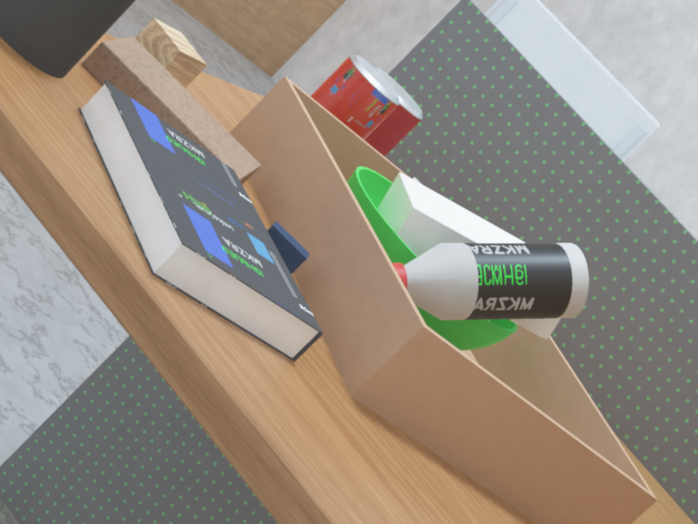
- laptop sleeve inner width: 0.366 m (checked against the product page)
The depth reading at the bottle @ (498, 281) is 1.368 m.
